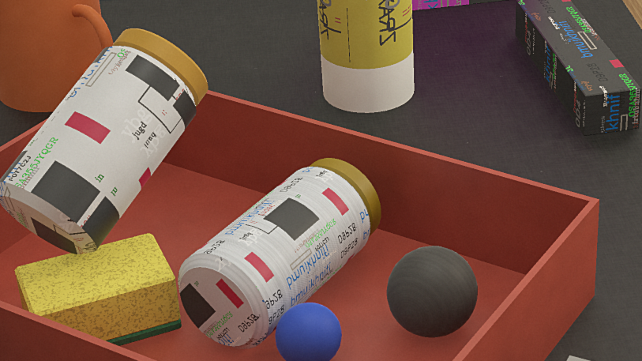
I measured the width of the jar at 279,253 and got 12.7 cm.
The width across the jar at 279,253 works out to 12.7 cm.
